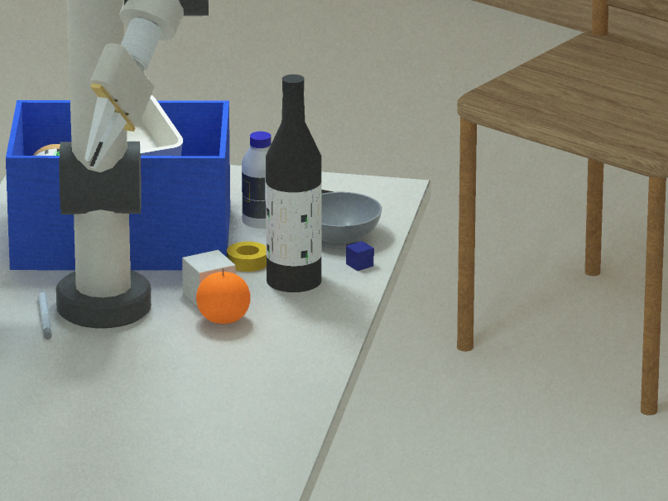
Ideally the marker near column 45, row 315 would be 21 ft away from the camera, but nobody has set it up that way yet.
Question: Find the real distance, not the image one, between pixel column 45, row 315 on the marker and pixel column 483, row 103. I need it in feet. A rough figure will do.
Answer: Approximately 5 ft.

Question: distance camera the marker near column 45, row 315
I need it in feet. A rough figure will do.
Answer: Approximately 18 ft.

